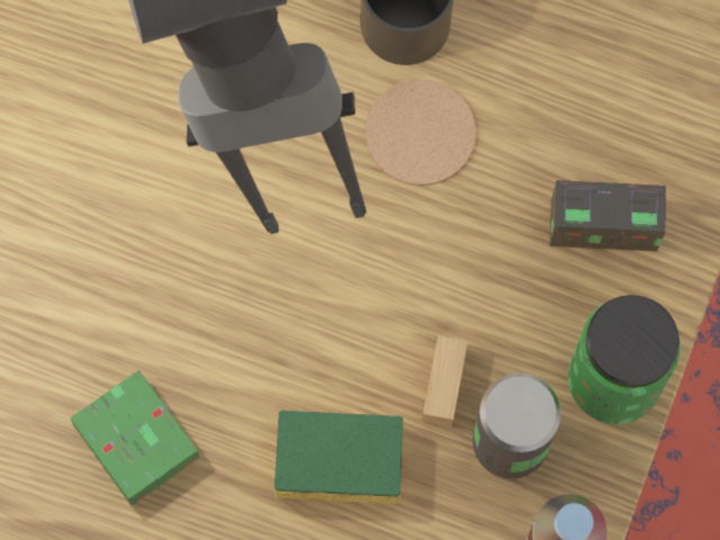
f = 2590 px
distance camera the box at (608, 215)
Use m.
Maybe 2.22 m.
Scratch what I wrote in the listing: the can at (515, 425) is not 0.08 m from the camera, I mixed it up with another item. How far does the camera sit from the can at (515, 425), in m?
It's about 2.11 m away.
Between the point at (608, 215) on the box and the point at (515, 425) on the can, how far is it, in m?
Roughly 0.22 m.
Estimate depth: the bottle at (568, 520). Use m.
2.08 m.
